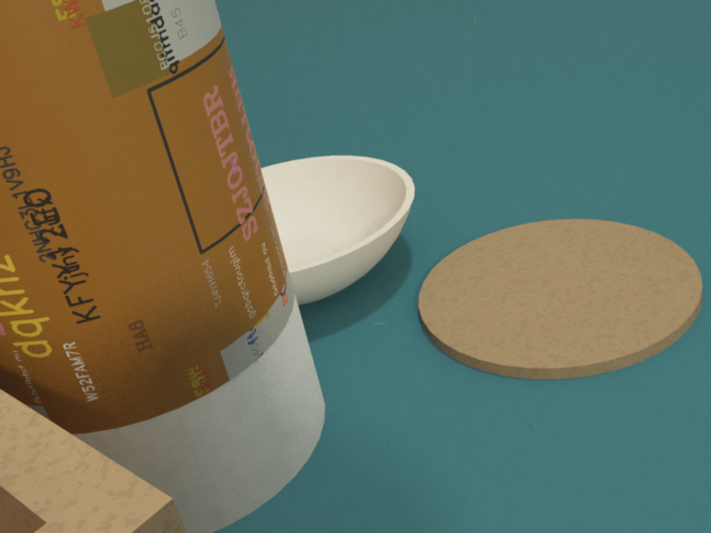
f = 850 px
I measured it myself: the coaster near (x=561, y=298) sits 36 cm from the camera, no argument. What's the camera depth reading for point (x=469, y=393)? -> 33 cm
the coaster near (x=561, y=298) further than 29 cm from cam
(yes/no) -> yes
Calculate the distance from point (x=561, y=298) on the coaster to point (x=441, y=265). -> 7 cm
